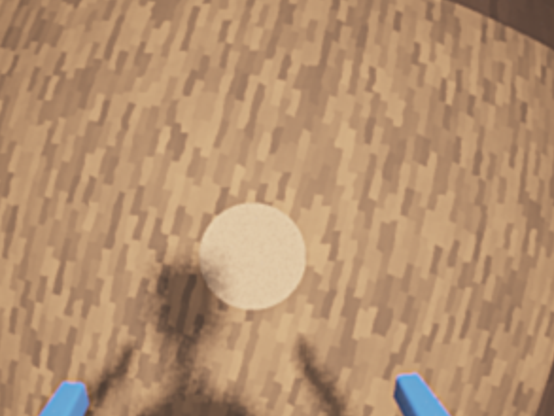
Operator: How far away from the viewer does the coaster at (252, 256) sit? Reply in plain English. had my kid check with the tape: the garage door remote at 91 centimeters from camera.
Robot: The distance between the lens and the coaster at (252, 256) is 37 centimeters.
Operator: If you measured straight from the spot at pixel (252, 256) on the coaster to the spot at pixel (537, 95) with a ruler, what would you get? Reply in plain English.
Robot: A string stretched from the spot at pixel (252, 256) on the coaster to the spot at pixel (537, 95) would measure 35.3 centimeters.
